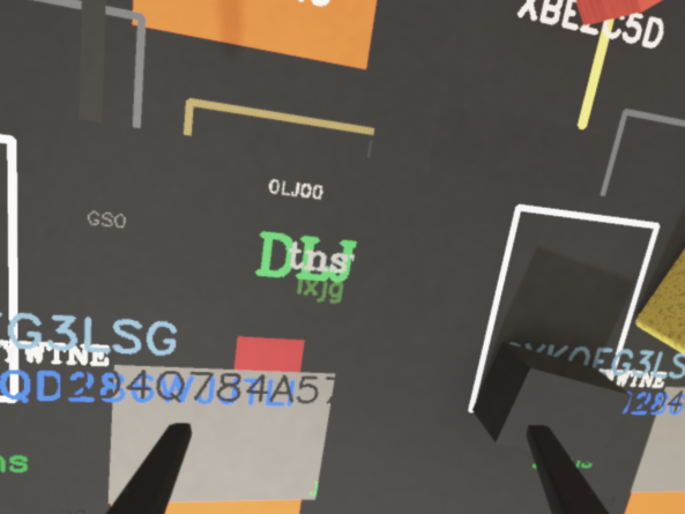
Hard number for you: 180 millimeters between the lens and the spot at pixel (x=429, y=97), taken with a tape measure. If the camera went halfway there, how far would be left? Going by the figure you gave, it's 90 millimeters.
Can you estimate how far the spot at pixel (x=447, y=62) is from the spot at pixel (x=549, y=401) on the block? 135 millimeters
